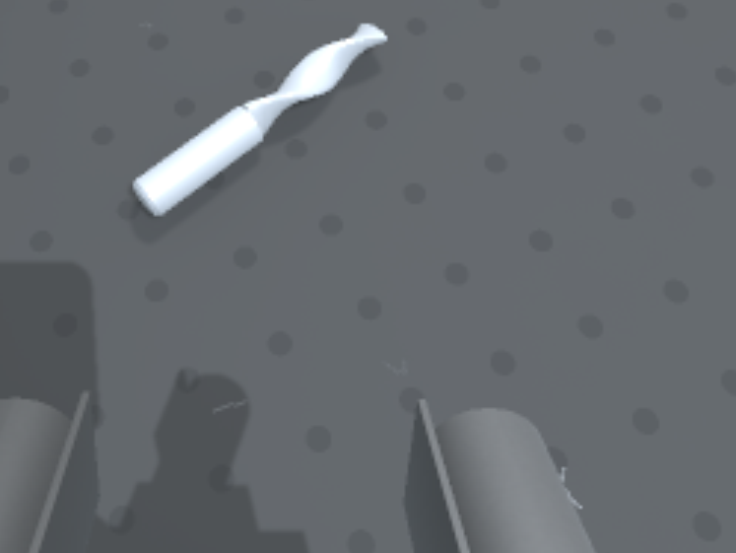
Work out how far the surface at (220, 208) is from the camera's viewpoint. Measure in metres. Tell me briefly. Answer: About 0.219 m from the camera.
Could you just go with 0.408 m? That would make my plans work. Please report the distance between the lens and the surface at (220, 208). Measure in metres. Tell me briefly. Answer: Somewhere near 0.219 m.
